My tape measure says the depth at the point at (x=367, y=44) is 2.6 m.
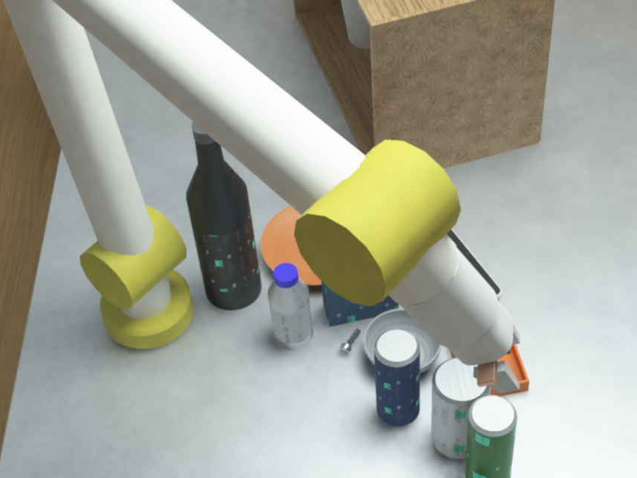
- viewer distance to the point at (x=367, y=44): 2.6 m
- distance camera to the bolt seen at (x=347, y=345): 2.1 m
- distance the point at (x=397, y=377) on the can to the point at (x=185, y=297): 0.4 m
